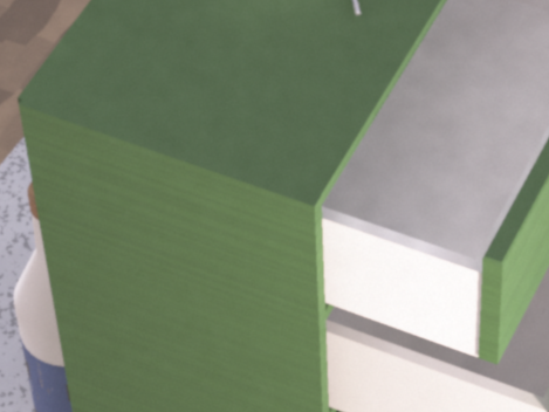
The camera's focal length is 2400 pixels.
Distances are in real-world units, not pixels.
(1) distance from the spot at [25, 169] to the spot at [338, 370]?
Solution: 0.67 m
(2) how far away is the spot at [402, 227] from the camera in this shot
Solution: 1.44 m
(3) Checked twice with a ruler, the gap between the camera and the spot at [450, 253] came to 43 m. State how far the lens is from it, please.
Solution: About 1.33 m, going by the photo. Is 43 m a typo?
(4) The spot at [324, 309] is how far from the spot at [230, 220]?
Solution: 0.08 m
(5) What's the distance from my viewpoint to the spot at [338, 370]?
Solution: 1.46 m
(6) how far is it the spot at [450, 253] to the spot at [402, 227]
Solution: 0.11 m
